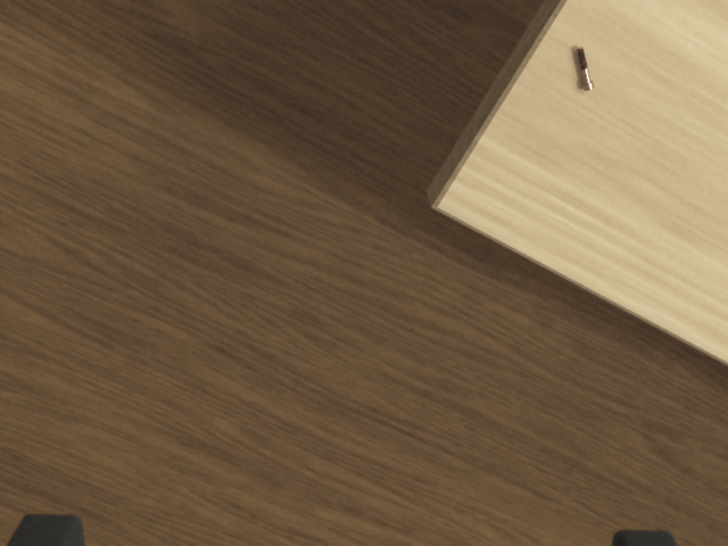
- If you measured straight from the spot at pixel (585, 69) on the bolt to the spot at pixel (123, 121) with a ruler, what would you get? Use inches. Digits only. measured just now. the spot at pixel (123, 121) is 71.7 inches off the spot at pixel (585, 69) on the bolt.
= 71.7
